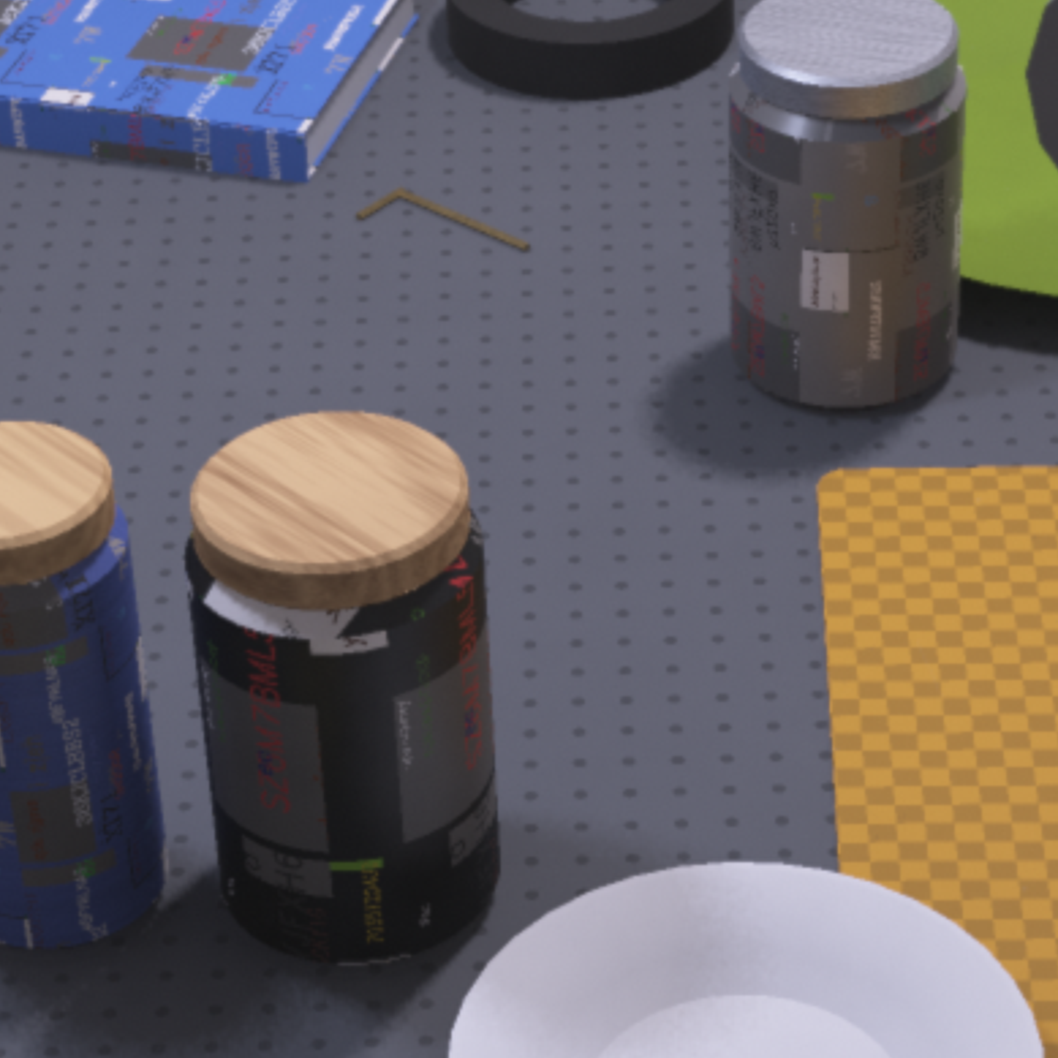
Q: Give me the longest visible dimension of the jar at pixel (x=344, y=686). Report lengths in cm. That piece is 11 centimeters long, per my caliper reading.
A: 11 centimeters.
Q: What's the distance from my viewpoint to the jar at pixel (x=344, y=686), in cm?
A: 69.8 centimeters from the camera.
